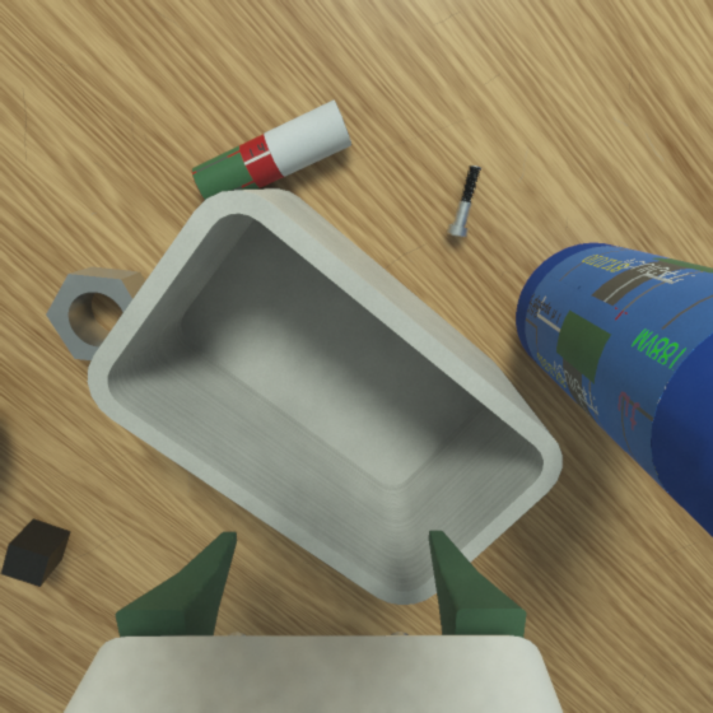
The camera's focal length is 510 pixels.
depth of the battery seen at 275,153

roughly 0.202 m

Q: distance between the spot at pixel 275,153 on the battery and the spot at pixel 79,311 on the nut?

roughly 0.115 m

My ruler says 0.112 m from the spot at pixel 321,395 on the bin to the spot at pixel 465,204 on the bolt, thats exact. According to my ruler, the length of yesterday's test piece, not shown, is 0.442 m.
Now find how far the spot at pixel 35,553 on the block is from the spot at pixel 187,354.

roughly 0.138 m

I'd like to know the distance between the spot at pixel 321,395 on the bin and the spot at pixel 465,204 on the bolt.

0.112 m

